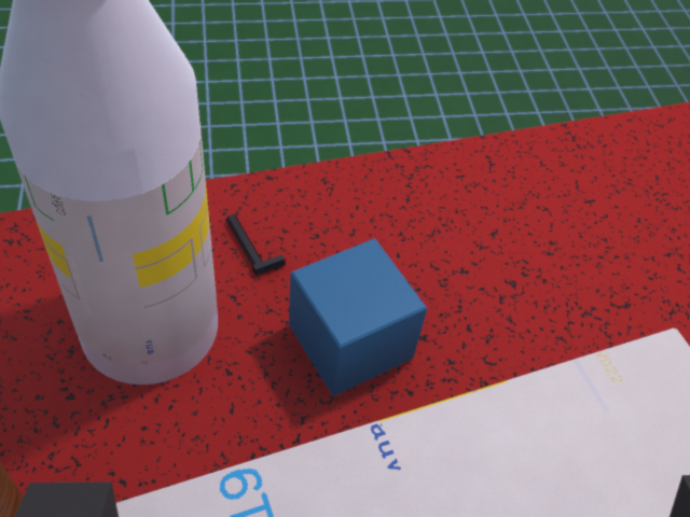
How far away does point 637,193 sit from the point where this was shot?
0.378 metres or so.
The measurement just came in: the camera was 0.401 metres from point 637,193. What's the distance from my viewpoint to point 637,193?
It's 0.401 metres away.
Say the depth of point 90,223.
0.234 metres from the camera.
